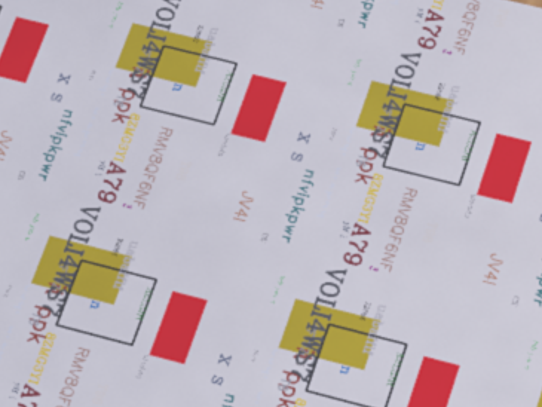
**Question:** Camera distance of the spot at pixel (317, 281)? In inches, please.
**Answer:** 36.5 inches.

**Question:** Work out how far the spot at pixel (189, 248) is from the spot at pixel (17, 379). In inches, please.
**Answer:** 2.5 inches.

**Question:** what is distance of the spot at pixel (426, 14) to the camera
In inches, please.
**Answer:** 38.1 inches.

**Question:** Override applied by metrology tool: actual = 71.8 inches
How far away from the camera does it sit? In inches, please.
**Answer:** 71.8 inches.

